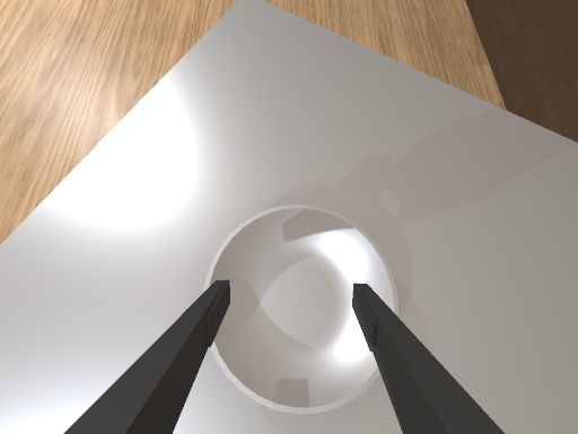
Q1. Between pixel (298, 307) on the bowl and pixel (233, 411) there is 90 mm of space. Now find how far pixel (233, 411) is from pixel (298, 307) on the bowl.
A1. As the crow flies, pixel (298, 307) on the bowl to pixel (233, 411) is 90 mm.

